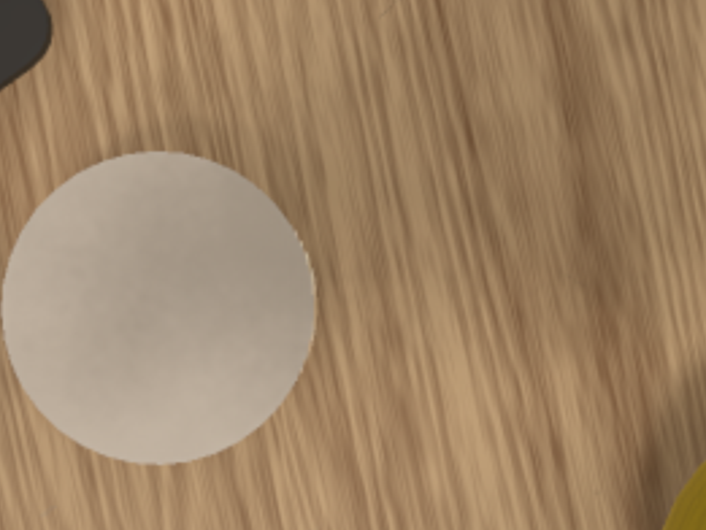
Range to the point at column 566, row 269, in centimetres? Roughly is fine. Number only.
21
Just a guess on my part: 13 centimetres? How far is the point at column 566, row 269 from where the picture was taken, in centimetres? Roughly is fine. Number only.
21
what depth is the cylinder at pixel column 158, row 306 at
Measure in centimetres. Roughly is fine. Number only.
19
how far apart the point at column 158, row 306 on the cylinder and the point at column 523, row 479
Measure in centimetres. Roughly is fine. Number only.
8
